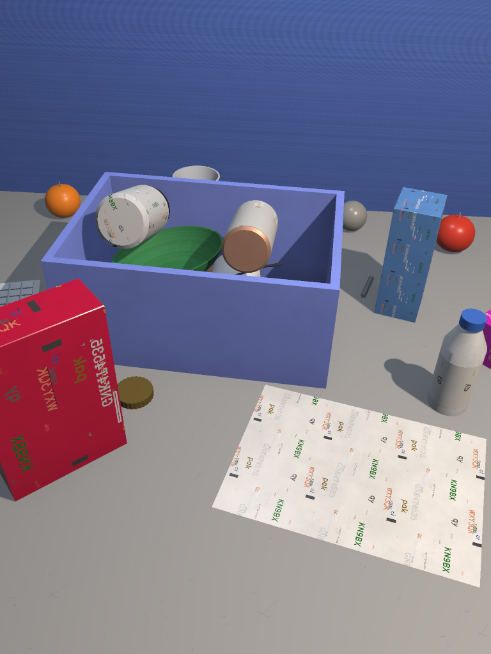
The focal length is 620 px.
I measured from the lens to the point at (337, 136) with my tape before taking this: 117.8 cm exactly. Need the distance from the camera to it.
117.8 cm
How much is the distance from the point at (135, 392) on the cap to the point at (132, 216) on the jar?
about 19.5 cm
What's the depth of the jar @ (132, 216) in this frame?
about 68.6 cm
